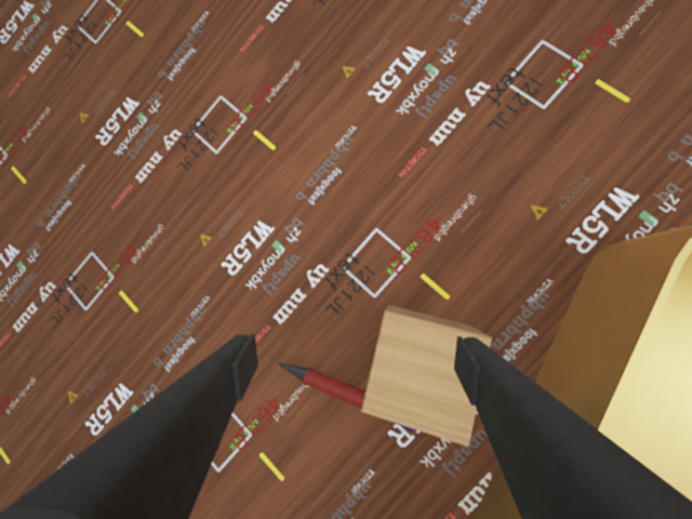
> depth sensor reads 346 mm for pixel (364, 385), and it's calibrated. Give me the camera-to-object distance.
346 mm
